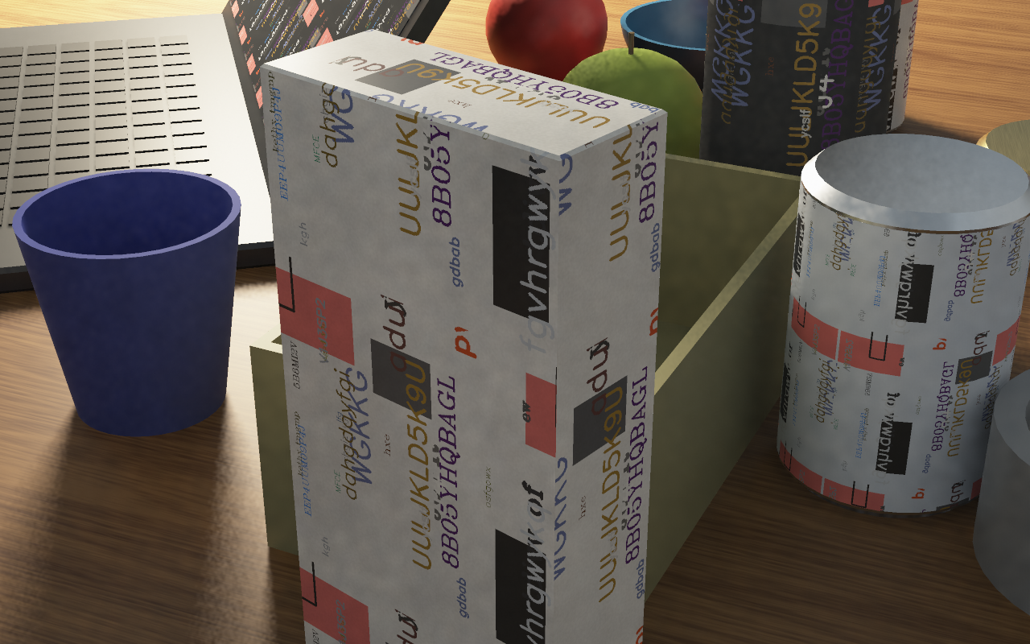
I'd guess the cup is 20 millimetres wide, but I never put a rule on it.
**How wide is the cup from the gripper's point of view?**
around 68 millimetres

